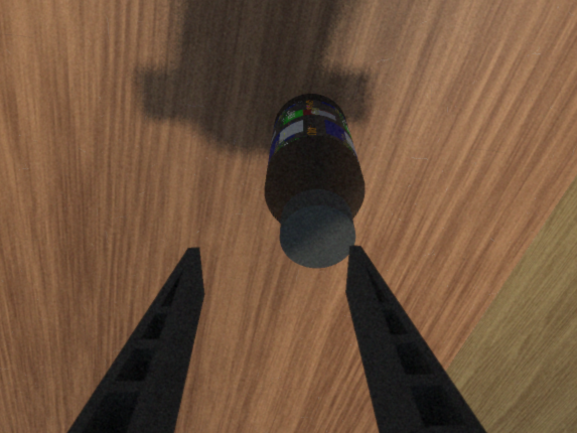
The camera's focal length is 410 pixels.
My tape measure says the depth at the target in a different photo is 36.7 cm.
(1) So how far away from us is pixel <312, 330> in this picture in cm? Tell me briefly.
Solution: The z-distance from the camera to pixel <312, 330> is 36.3 cm.
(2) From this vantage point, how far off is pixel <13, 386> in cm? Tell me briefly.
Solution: The distance from the camera to pixel <13, 386> is 41.3 cm.
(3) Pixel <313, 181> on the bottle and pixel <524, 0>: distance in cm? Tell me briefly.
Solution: Pixel <313, 181> on the bottle and pixel <524, 0> are 16.8 cm apart.
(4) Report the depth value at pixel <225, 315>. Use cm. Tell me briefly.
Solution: Pixel <225, 315> has a depth from the camera of 35.6 cm.
